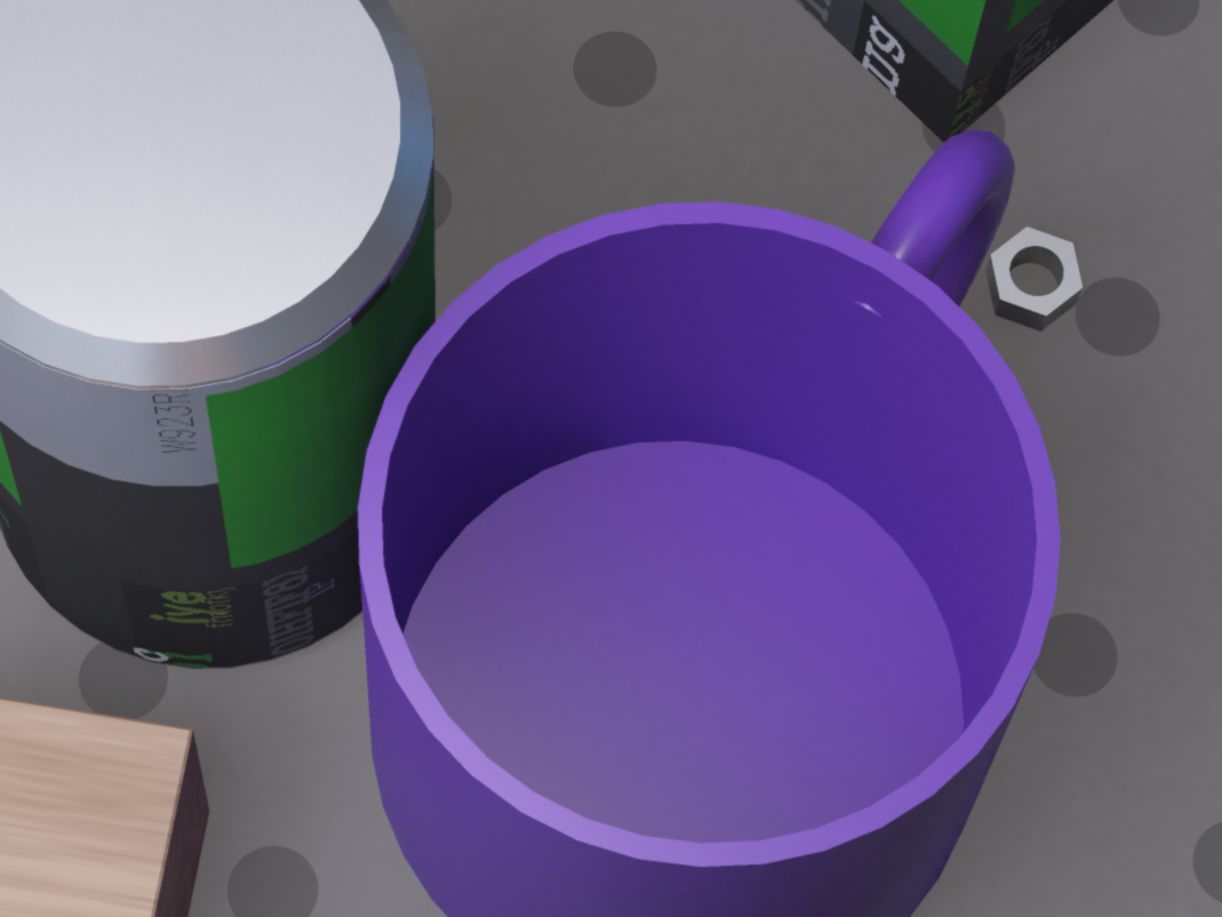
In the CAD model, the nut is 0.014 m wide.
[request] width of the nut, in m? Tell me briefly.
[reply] The nut measures 0.014 m across.
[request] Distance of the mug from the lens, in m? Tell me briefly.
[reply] Measured from the camera, the mug is 0.597 m away.
